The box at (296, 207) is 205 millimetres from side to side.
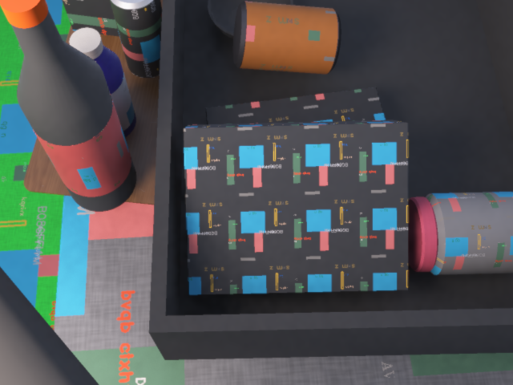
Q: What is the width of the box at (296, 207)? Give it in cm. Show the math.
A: Actual span = 20.5 cm (from the question)
So the width is 20.5 cm.
